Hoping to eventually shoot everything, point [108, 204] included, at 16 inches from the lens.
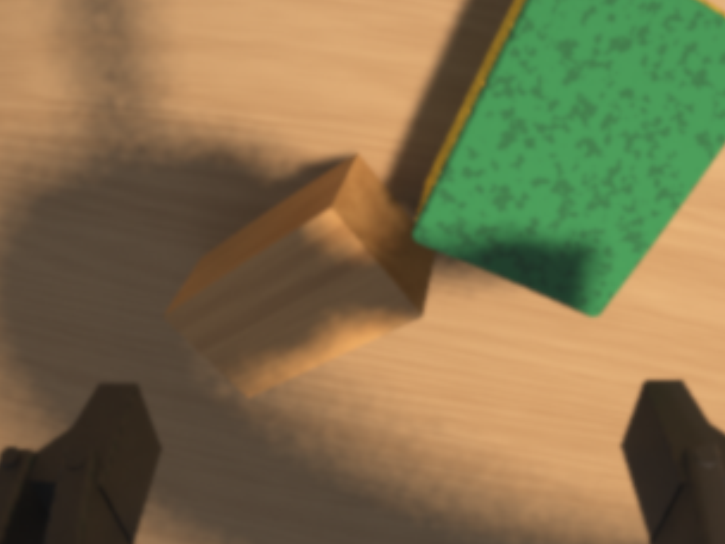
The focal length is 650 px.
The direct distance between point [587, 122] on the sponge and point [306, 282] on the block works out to 3.8 inches.
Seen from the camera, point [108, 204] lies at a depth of 9.8 inches.
